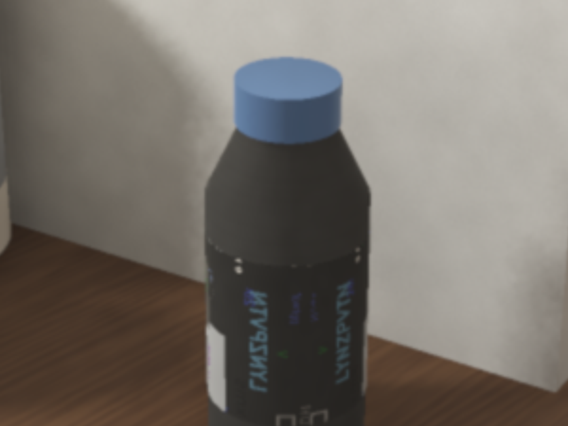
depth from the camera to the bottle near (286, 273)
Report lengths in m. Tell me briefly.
About 0.525 meters from the camera.
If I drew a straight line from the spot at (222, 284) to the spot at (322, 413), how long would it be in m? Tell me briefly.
About 0.049 meters apart.
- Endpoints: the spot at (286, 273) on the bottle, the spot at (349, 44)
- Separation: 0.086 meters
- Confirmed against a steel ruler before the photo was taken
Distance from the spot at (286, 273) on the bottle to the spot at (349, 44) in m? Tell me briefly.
From what you told me, 0.086 meters.
